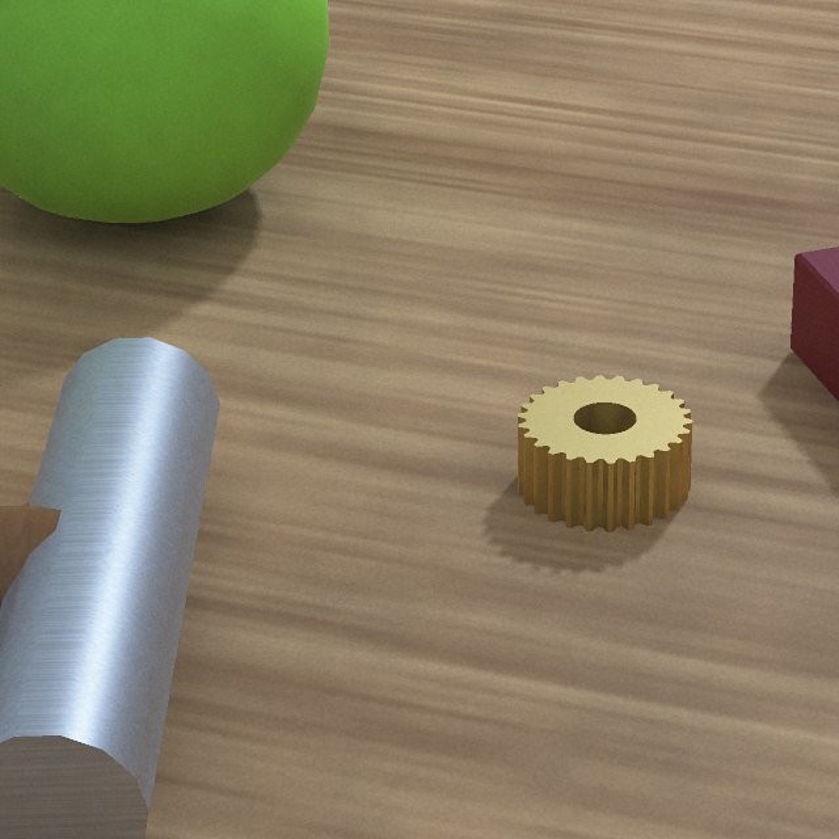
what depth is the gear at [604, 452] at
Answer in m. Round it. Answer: 0.45
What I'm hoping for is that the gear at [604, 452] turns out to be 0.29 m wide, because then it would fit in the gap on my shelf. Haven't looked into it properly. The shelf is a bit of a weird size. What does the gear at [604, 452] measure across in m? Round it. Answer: 0.03
